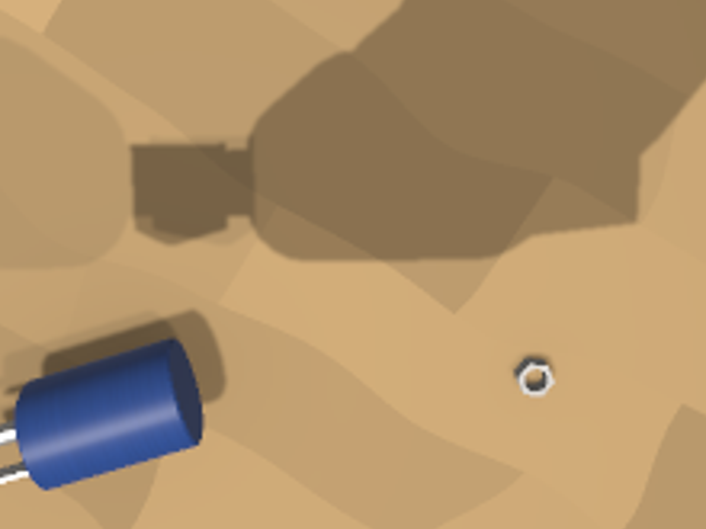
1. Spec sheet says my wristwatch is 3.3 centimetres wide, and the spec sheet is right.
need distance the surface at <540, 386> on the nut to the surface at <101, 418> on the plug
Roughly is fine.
Approximately 13 centimetres
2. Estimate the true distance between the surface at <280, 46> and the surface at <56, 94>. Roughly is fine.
Approximately 6 centimetres
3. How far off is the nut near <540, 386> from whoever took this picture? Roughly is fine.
Approximately 30 centimetres
